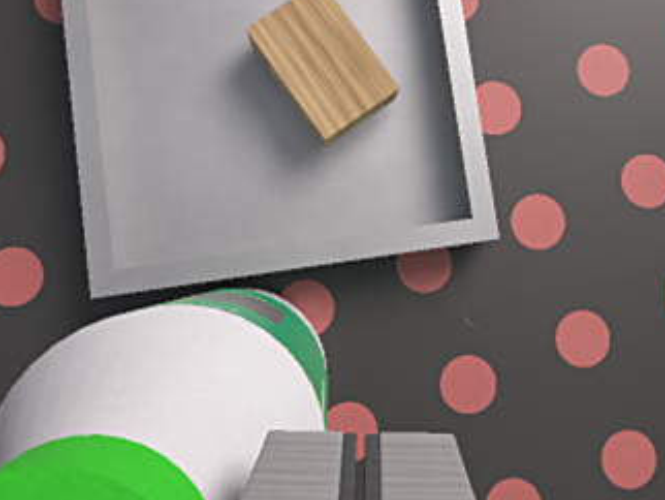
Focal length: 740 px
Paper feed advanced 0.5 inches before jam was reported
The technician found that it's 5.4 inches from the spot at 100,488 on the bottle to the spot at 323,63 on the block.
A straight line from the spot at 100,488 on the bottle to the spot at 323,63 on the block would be 5.4 inches long.
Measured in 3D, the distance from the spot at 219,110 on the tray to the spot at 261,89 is 0.5 inches.
